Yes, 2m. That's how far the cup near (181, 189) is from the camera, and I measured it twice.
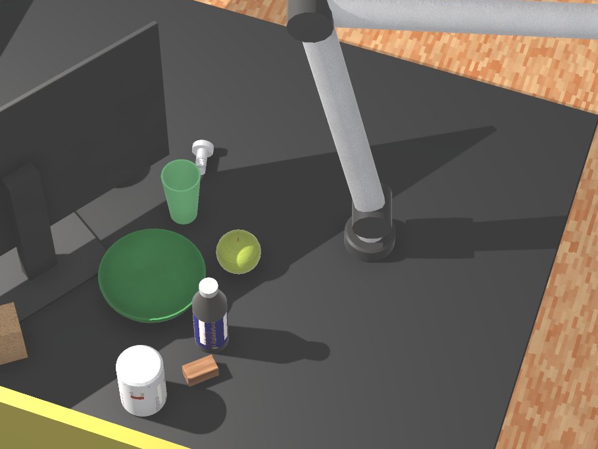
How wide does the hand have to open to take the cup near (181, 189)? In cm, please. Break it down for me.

Distance from the camera = 200.0 cm (from the question)
Endpoints: (164, 191), (199, 191)
Size in pixels = 199 - 164 = 35 px
Focal length: about 1680 px
Actual size = distance from the camera * size in pixels / focal length = 200.0 * 35 / 1680 = 4.2 cm
